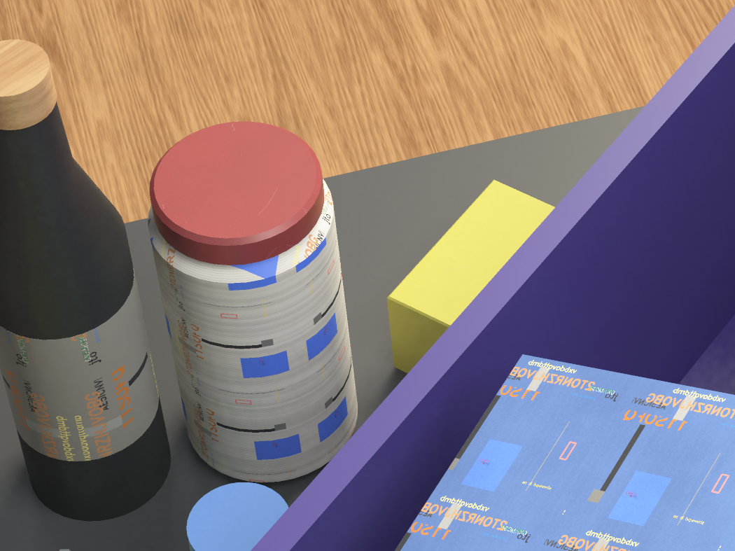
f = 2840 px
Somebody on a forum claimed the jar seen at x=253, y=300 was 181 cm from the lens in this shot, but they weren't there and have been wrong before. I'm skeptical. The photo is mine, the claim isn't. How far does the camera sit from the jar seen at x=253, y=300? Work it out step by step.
Real size ≈ 7.1 cm
Edge pixels: (166, 317), (342, 285)
Size in pixels = √((342 − 166)² + (317 − 285)²) = 179 px
Depth = focal length × real size / size in pixels = 2840 × 7.1 / 179 = 112.6 cm
